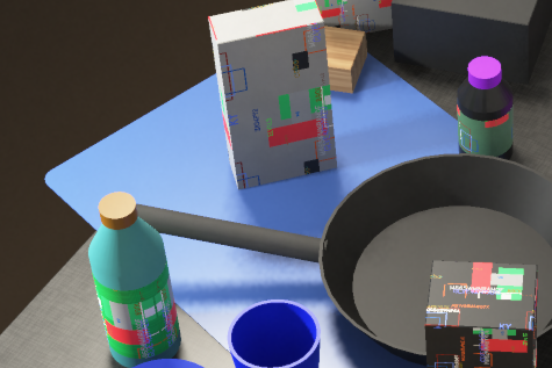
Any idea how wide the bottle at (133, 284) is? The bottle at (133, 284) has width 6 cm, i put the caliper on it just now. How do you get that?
Real size = 6.0 cm (given)
There's nothing to calculate: the width is 6.0 cm.
